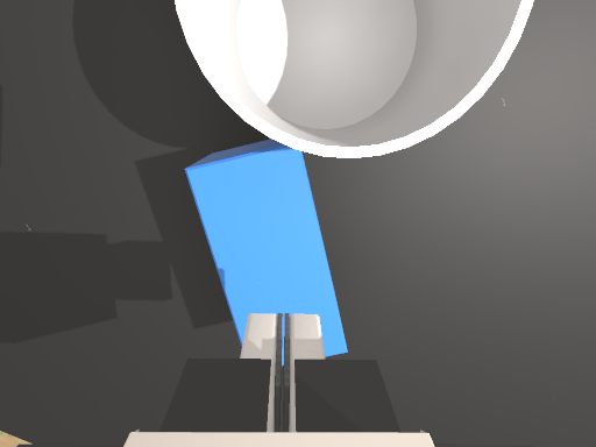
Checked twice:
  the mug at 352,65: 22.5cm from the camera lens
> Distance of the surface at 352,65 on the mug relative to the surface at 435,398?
Straight line: 24.8cm.
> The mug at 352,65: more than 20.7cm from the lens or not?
Yes.
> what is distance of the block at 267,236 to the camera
Depth: 19cm.
